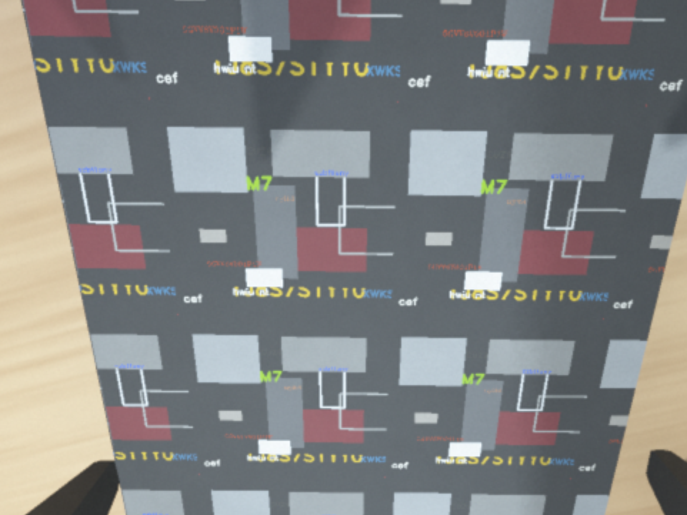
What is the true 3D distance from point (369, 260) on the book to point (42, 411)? 16 cm.
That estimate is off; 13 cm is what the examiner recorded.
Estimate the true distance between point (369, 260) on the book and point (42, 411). 13 cm.
